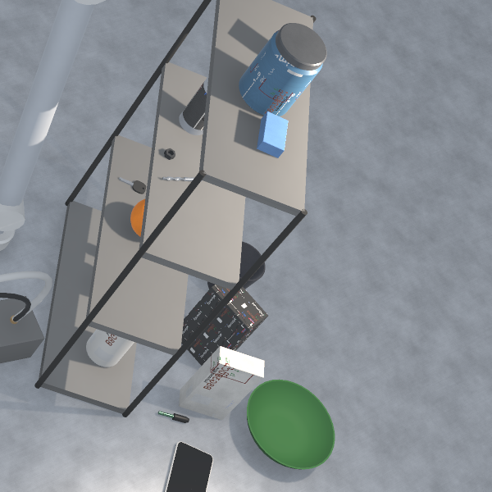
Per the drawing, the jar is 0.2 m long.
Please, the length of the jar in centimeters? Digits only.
20
